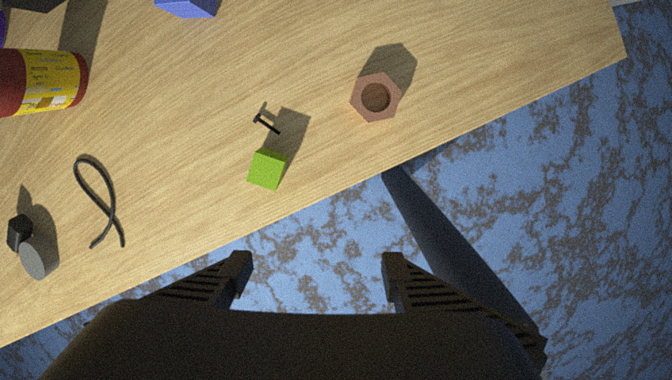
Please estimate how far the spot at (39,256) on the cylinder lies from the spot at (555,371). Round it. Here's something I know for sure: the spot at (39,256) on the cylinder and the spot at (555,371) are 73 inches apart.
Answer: 73 inches
